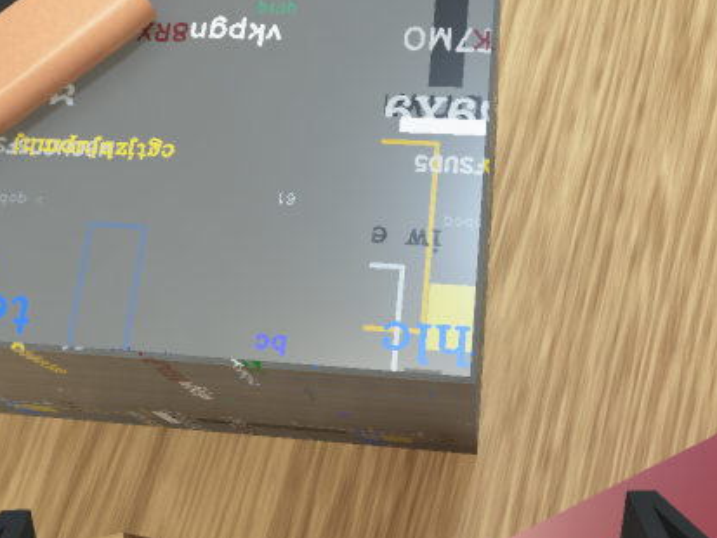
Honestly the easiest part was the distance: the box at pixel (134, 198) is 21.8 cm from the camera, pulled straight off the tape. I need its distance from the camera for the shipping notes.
21.8 cm
